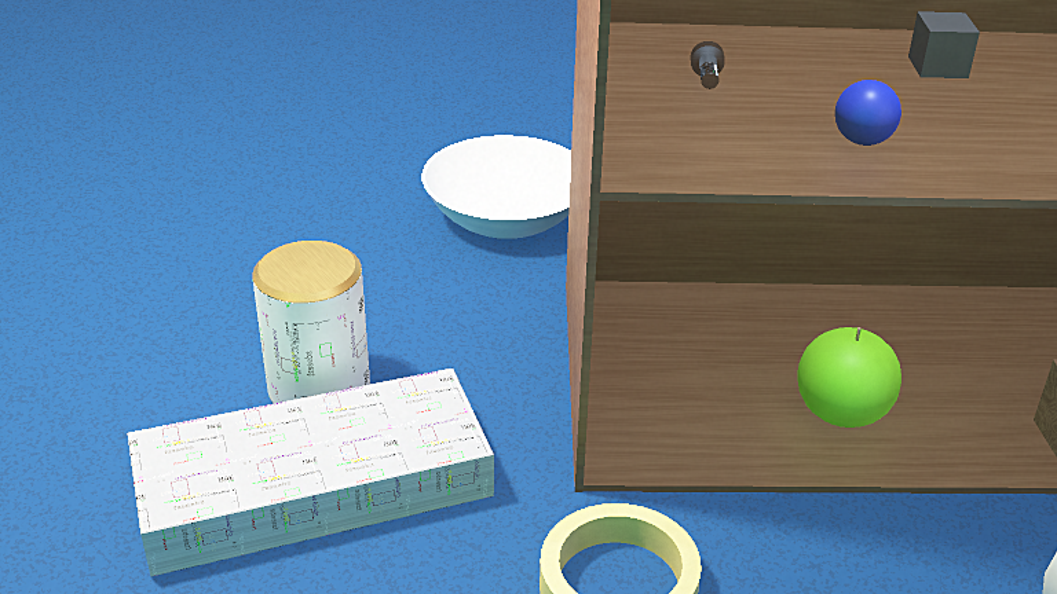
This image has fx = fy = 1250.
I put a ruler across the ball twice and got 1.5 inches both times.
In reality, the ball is 1.5 inches wide.
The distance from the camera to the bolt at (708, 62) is 32.4 inches.
